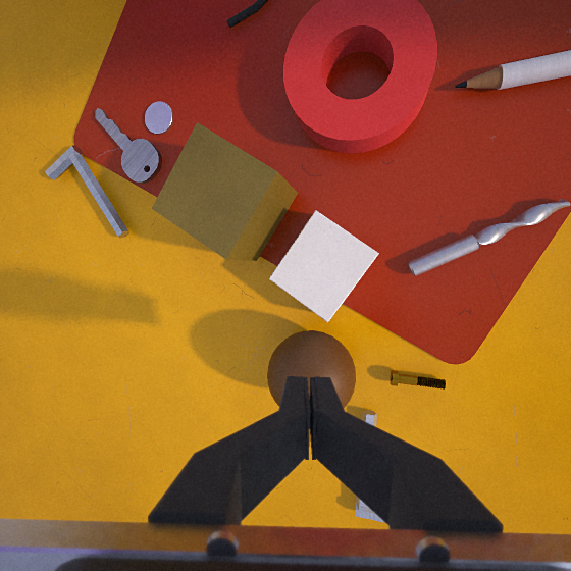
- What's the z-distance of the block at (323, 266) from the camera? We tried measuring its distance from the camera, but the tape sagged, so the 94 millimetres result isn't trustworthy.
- Roughly 163 millimetres
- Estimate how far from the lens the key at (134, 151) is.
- Roughly 200 millimetres
